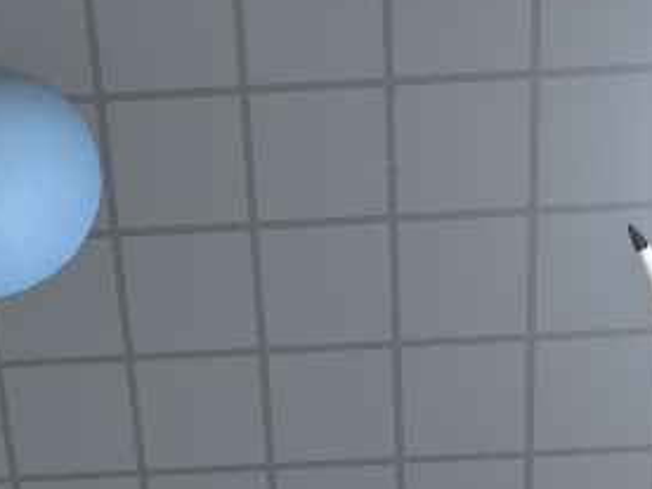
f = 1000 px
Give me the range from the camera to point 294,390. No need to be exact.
Estimated at 23 centimeters.

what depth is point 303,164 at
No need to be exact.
Estimated at 21 centimeters.

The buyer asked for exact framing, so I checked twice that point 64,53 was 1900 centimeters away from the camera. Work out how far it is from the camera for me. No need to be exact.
It looks closer to 20 centimeters, so I'd double-check that 1900 centimeters.

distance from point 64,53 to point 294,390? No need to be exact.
Around 9 centimeters, point to point.

